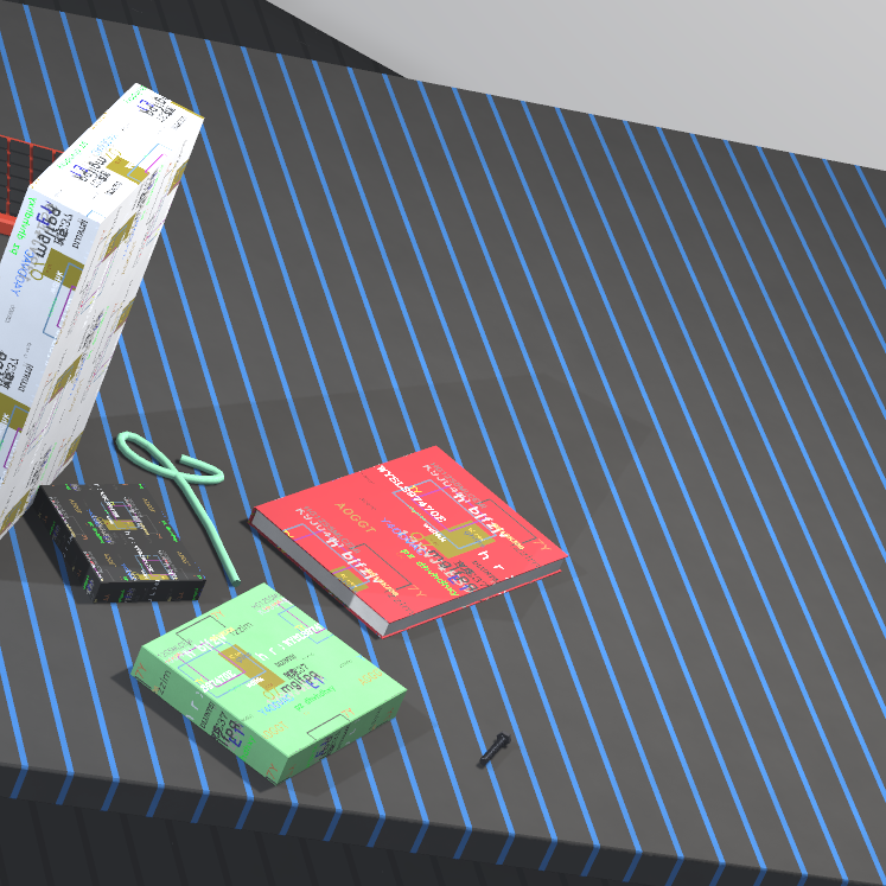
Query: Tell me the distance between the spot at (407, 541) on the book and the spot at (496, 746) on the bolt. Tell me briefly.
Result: About 0.22 meters, straight-line.
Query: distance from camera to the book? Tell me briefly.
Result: The camera is 3.83 meters from the book.
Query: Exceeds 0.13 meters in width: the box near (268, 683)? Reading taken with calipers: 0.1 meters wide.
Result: No.
